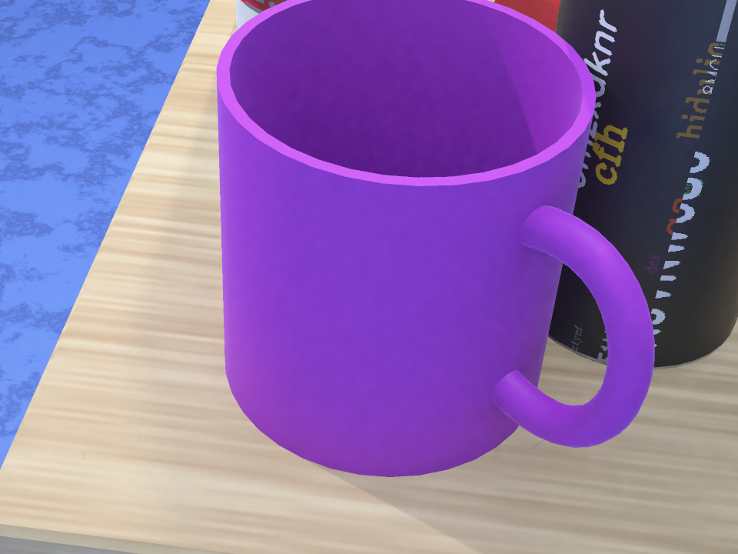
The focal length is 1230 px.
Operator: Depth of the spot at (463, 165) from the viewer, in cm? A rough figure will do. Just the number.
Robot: 35
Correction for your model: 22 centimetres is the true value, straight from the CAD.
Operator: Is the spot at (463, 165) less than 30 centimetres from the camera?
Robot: Yes
